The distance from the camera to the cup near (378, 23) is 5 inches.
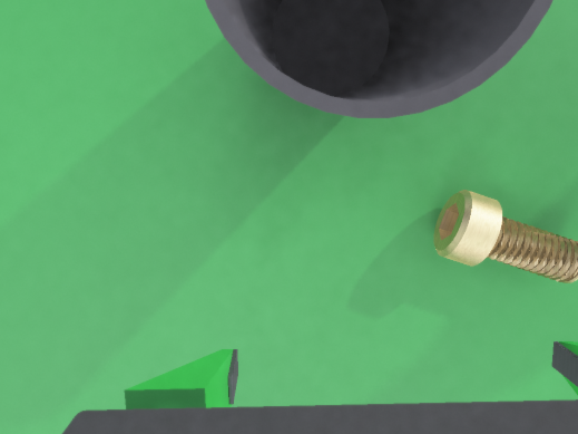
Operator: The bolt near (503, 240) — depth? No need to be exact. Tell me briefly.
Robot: 5 inches.
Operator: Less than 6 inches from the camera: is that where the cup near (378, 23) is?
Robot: yes
